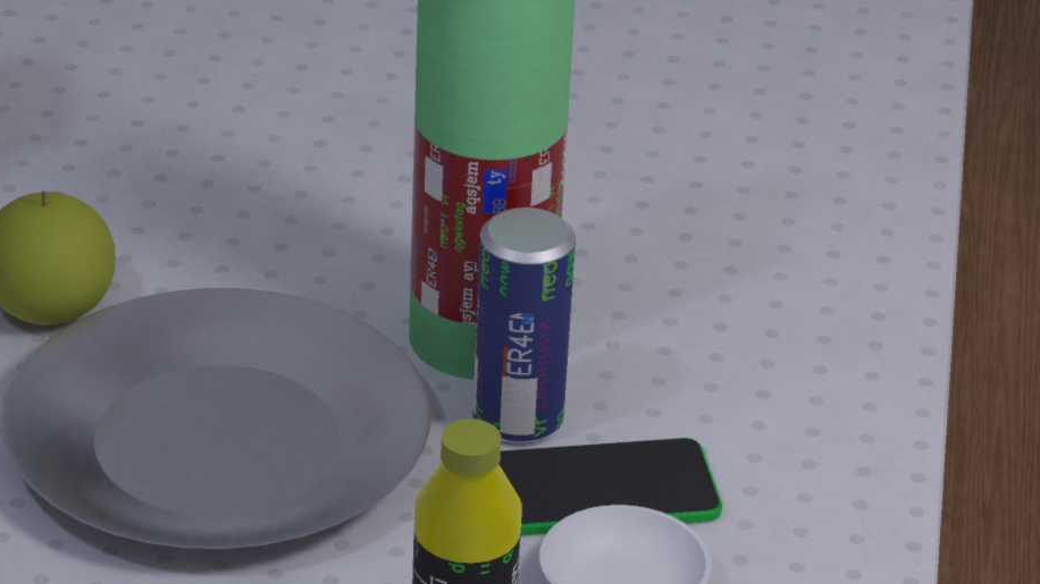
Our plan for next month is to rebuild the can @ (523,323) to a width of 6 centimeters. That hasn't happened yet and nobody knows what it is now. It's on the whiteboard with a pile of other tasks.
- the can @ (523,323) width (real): 5 centimeters.
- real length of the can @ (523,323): 14 centimeters.
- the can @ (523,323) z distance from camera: 170 centimeters.
